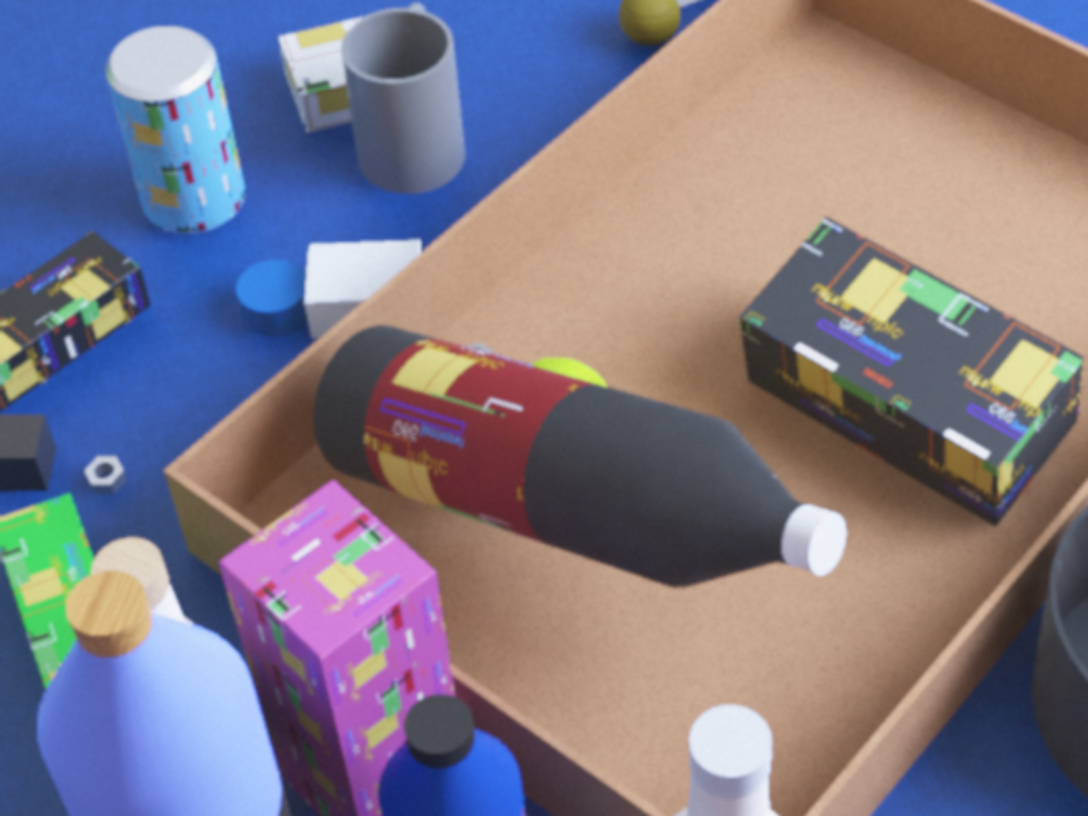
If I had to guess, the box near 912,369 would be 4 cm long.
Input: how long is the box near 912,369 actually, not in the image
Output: 19 cm
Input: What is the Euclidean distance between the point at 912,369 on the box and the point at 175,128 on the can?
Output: 47 cm
